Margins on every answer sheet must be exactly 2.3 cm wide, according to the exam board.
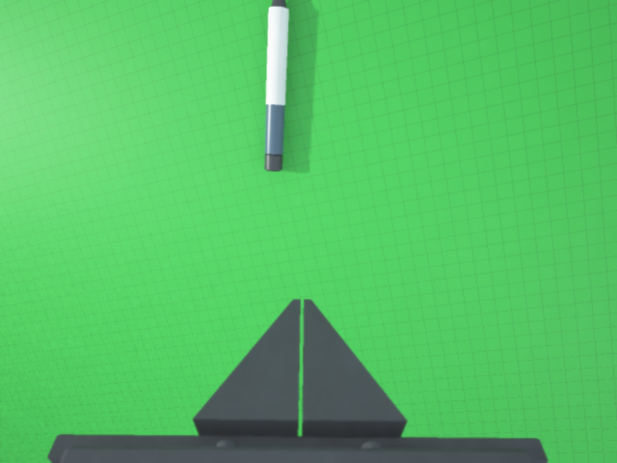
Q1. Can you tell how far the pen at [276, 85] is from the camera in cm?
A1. 22 cm

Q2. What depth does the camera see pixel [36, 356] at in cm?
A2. 32 cm

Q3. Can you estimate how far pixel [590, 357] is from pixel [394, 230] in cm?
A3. 13.5 cm

